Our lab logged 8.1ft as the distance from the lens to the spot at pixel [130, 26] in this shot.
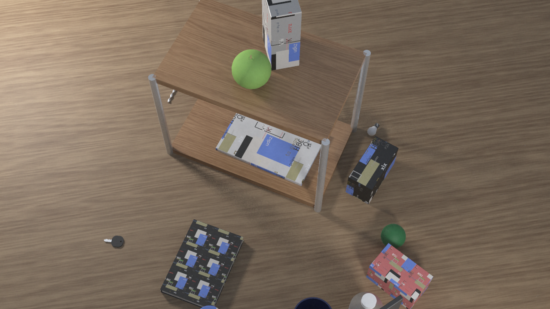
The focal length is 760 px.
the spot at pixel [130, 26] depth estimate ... 8.1ft.
